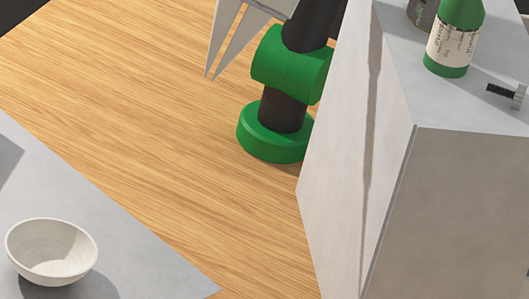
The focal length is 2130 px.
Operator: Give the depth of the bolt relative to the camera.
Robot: 2.31 m
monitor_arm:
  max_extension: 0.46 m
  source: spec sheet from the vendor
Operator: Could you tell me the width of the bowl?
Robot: 0.1 m
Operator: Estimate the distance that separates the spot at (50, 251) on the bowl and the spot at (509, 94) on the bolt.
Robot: 0.58 m
